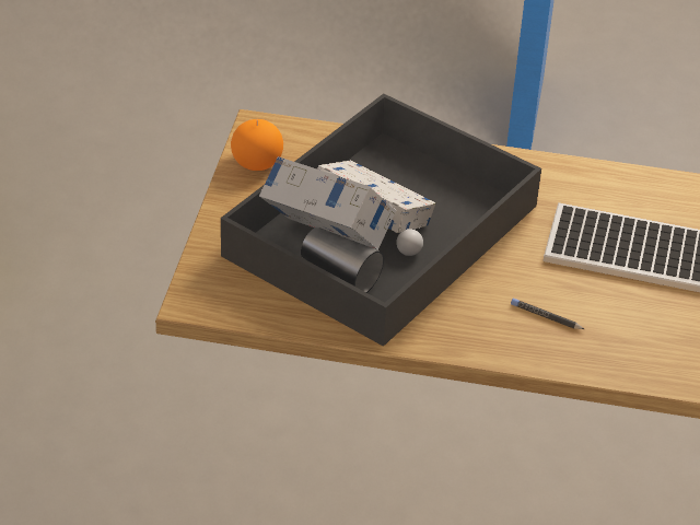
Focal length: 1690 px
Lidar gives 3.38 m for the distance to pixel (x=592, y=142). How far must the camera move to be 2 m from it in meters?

1.38

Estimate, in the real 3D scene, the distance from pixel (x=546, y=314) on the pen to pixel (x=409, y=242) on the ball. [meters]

0.19

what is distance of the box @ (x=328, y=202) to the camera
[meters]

2

